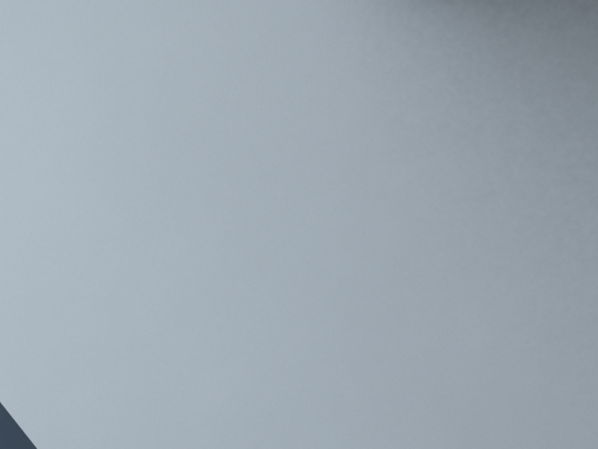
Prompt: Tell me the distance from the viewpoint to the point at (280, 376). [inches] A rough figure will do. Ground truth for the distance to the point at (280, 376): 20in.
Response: 20in

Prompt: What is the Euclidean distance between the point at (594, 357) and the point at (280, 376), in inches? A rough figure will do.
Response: roughly 4in

